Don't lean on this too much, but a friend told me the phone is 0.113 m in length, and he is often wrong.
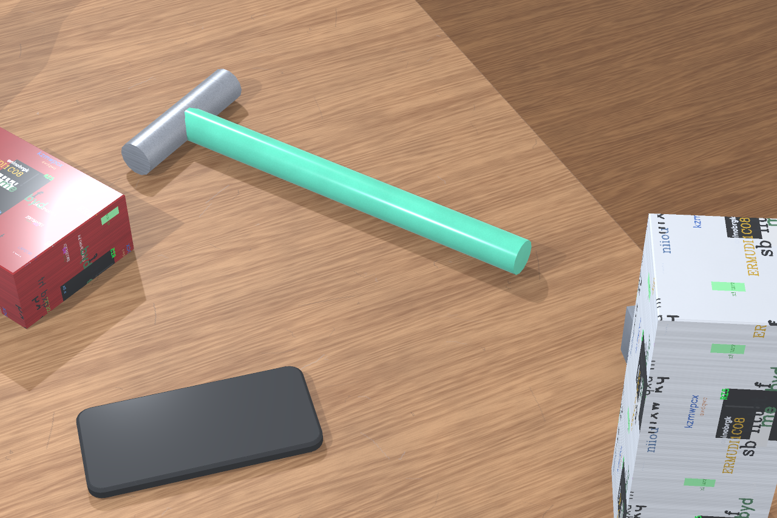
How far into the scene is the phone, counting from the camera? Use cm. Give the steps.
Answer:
Physical size ≈ 14.0 cm
Endpoints: (82, 456), (312, 404)
Apparent size = √((312 − 82)² + (456 − 404)²) = 236 px
Focal length ≈ 1470 px
Distance from the camera = focal length × physical size / apparent size = 1470 × 14.0 / 236 = 87.2 cm
